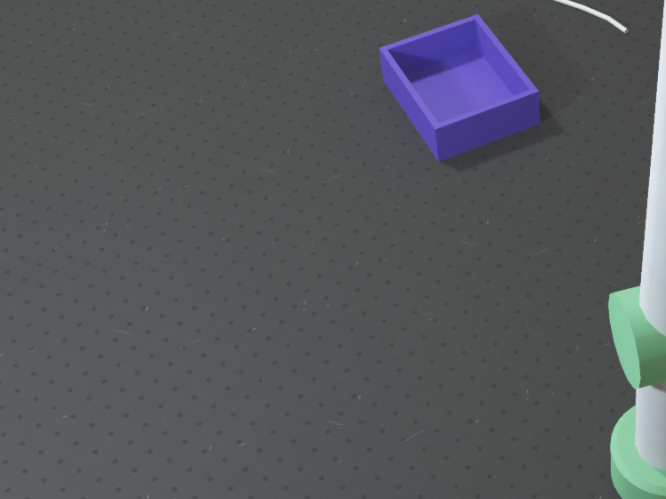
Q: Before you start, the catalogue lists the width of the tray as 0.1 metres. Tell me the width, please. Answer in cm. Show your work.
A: Actual span = 10.0 cm (given)
So the width is 10.0 cm.
